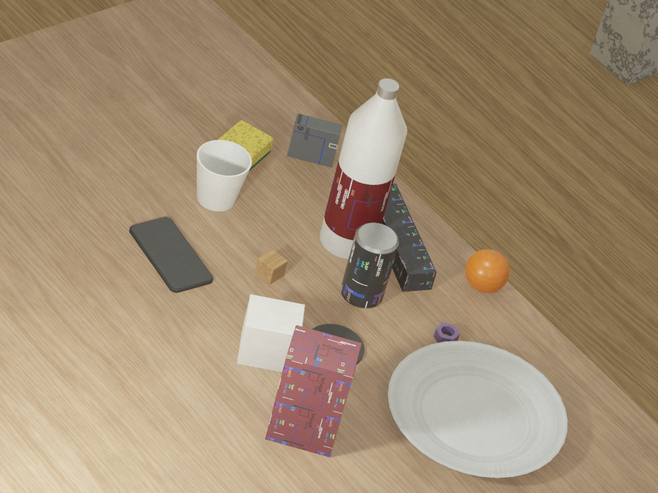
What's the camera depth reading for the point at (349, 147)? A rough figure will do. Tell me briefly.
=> I'd estimate 3.3 meters.
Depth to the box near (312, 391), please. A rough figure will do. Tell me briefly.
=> About 3.1 meters.
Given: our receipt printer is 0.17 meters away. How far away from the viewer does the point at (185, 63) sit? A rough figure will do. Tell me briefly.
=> Around 3.7 meters.
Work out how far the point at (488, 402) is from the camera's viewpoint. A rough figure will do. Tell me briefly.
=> Estimated at 3.3 meters.
